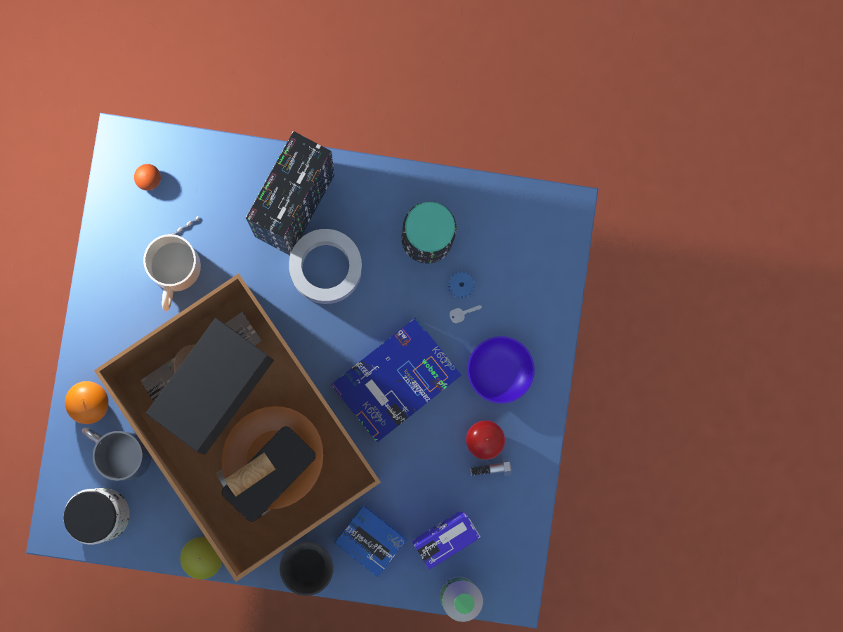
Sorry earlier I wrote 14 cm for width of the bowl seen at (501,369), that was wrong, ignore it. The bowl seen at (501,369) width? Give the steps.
Distance ≈ 266.5 cm
Opposite edges: (477, 346), (524, 392)
Size in pixels = √((524 - 477)² + (392 - 346)²) = 66 px
Focal length ≈ 1670 px
True size = distance · size in pixels / focal length = 266.5 · 66 / 1670 = 10.5 cm
